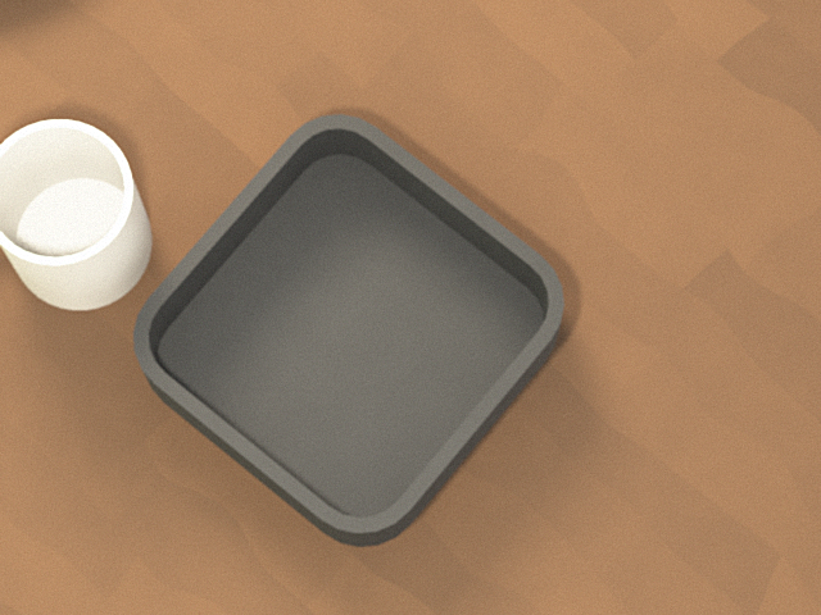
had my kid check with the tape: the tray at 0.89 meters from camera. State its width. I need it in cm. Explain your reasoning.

Depth = 89.0 cm, as given
Opposite edges: (218, 219), (482, 436)
Apparent size = sqrt((482 - 218)**2 + (436 - 219)**2) = 342 px
Focal length ~ 2410 px
Physical size = depth * apparent size / focal length = 89.0 * 342 / 2410 = 12.6 cm
